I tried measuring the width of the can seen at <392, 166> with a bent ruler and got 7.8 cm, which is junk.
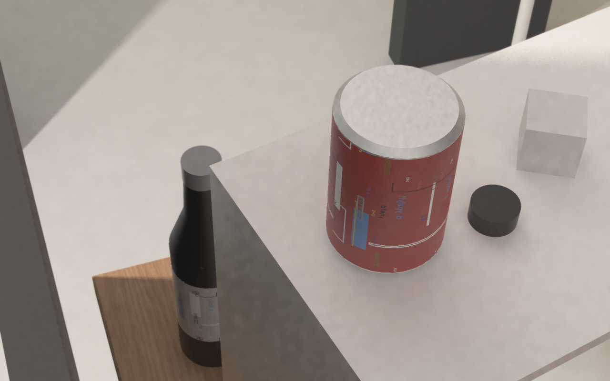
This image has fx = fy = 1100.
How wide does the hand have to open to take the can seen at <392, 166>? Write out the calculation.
Distance from the camera ≈ 62.9 cm
Edges: (329, 158), (453, 179)
Span in pixels = sqrt((453 - 329)^2 + (179 - 158)^2) = 126 px
True span = distance from the camera * span in pixels / focal length = 62.9 * 126 / 1100 = 7.2 cm
